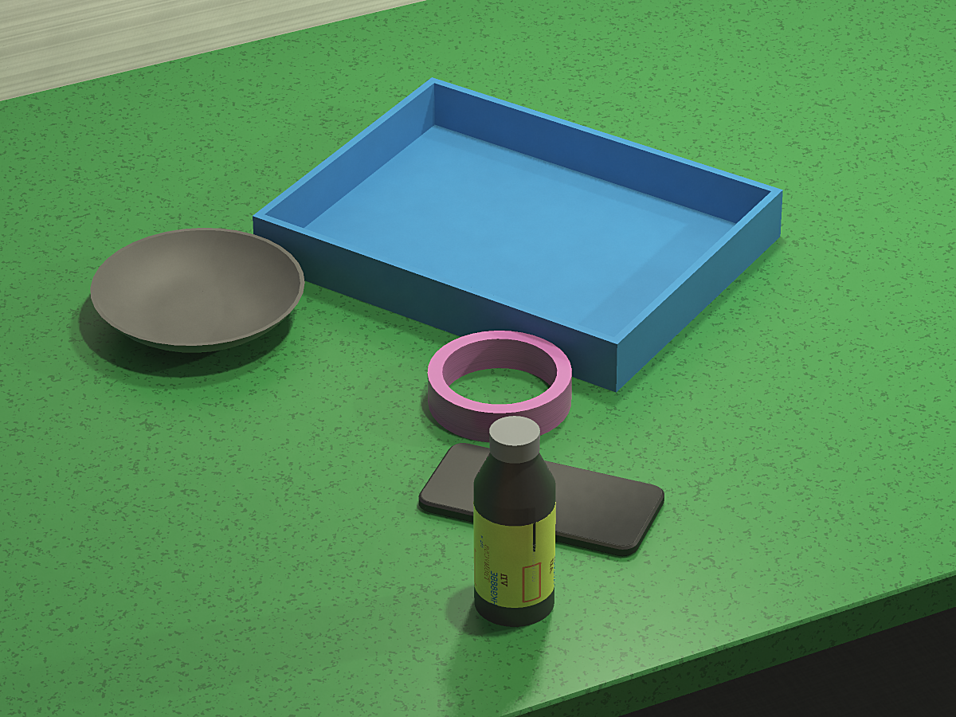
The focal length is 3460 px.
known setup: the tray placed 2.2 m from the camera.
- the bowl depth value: 2.1 m
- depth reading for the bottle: 1.8 m
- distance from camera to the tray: 2.2 m
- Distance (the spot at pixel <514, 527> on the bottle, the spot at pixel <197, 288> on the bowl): 0.4 m
